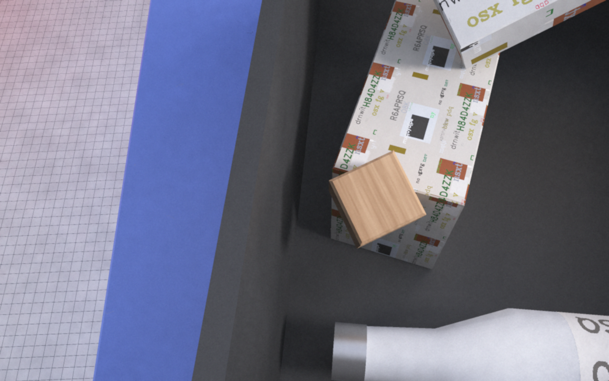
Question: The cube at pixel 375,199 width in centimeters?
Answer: Somewhere near 3.4 centimeters.

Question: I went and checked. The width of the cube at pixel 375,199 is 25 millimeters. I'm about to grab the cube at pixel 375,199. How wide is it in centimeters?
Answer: From what you told me, 2.5 centimeters.

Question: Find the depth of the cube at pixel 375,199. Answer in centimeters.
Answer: The camera is 17.4 centimeters from the cube at pixel 375,199.

